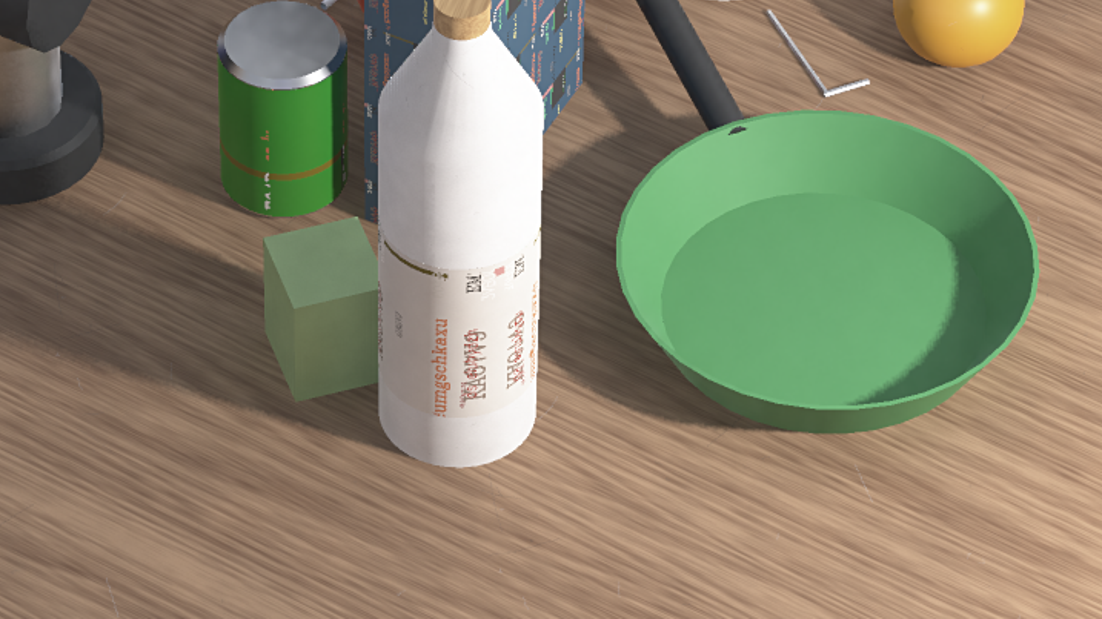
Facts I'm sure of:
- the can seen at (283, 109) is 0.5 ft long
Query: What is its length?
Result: 0.5 ft
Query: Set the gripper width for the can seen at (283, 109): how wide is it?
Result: 0.3 ft
